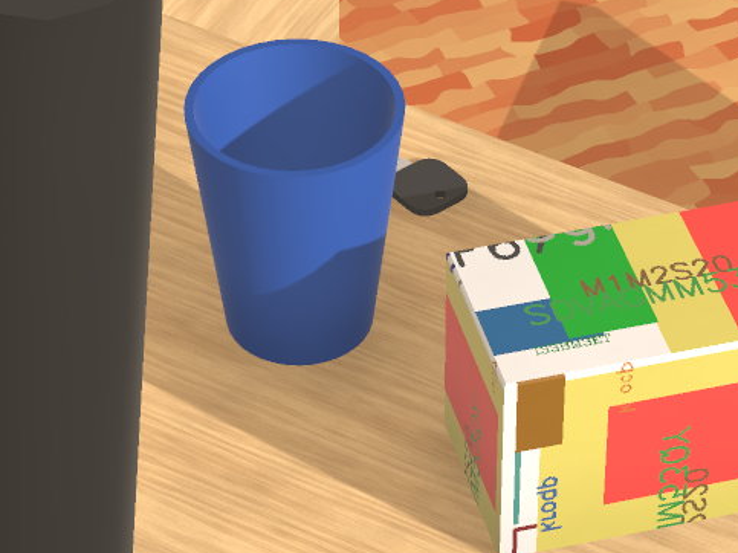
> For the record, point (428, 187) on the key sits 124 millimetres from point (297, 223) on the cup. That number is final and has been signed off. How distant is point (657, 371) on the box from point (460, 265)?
approx. 72 millimetres
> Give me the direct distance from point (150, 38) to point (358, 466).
approx. 374 millimetres
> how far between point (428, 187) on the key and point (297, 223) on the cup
124 millimetres
